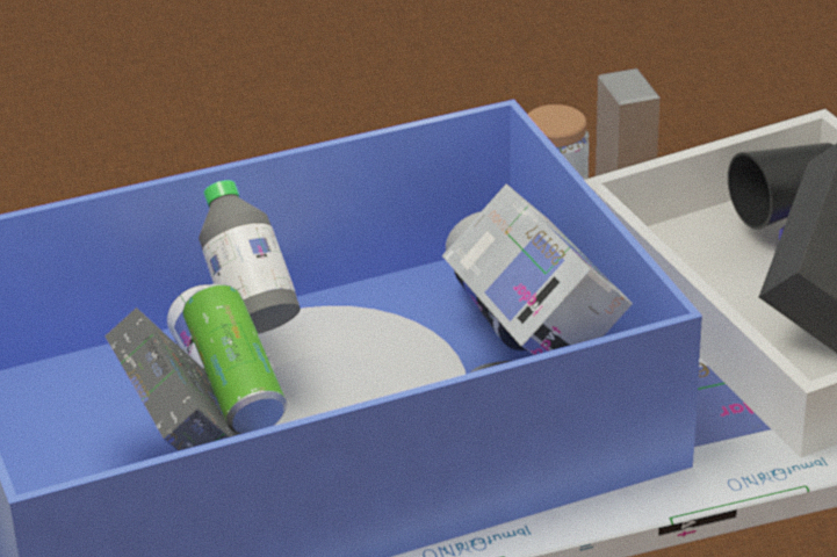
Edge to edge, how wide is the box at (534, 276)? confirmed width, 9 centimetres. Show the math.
Real size = 9.0 cm, as given
So the width is 9.0 cm.
